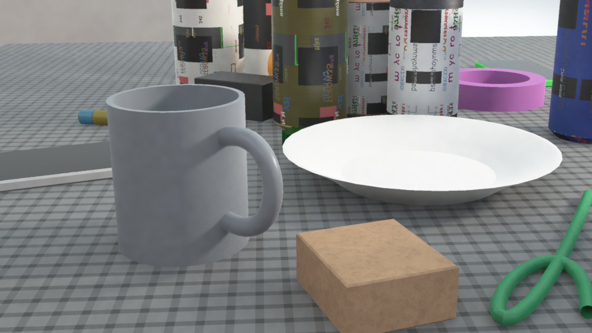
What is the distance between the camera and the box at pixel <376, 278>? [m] 0.302 metres
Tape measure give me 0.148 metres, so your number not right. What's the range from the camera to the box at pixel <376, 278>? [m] 0.148 metres
